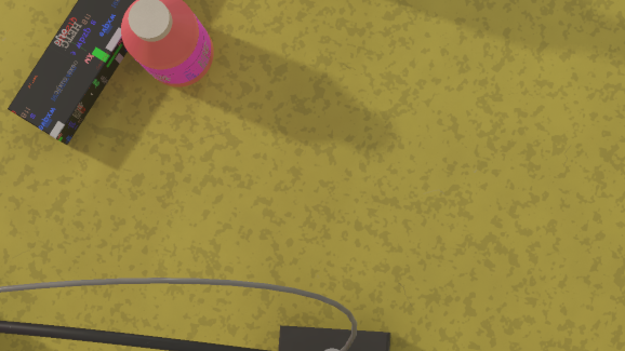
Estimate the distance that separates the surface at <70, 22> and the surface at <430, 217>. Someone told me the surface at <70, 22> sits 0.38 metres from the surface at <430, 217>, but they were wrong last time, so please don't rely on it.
Roughly 0.32 metres.
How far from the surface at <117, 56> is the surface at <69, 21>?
About 0.05 metres apart.
